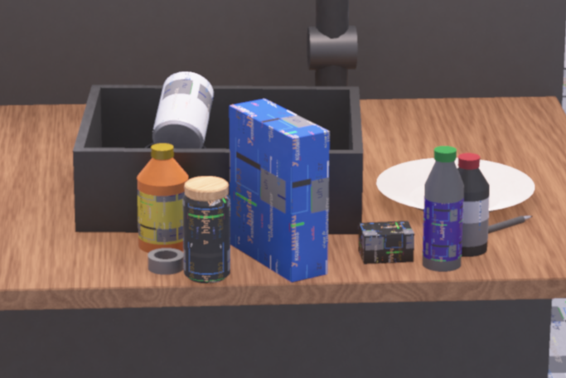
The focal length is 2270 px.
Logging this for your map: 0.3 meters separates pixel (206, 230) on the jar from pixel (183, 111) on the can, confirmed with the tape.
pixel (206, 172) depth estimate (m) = 3
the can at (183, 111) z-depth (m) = 3.1
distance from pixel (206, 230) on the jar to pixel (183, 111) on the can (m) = 0.3
